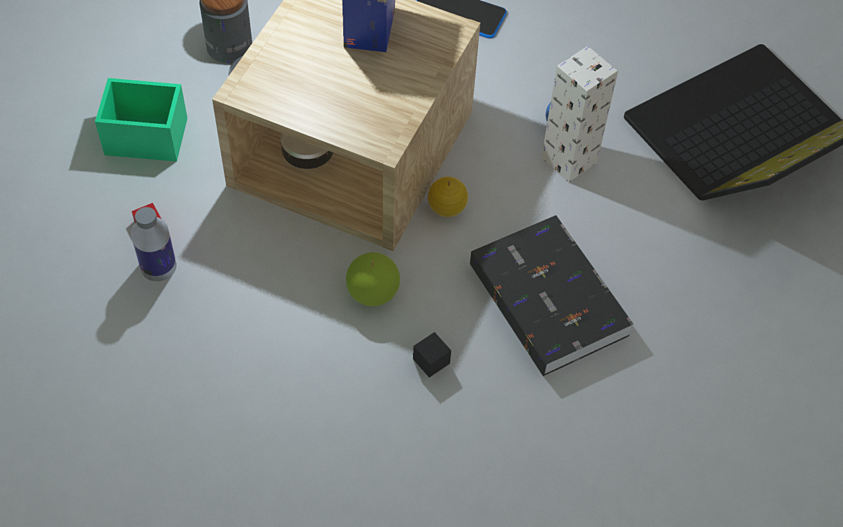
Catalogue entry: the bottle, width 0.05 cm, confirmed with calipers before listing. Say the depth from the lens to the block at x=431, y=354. 1.86 m
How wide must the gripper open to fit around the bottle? I think there's been a mix-up: it looks like 0.05 m, not 0.05 cm.
